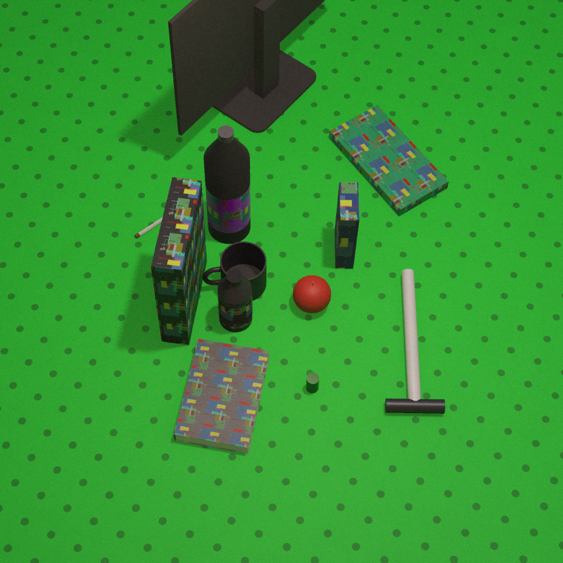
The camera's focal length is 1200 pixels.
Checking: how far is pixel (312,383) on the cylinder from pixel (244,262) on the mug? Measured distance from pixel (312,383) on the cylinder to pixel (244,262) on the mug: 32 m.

About 32 cm, going by the photo. Is 32 m a typo?

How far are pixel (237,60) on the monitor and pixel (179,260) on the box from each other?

Around 58 cm.

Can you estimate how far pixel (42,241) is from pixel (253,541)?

77 cm

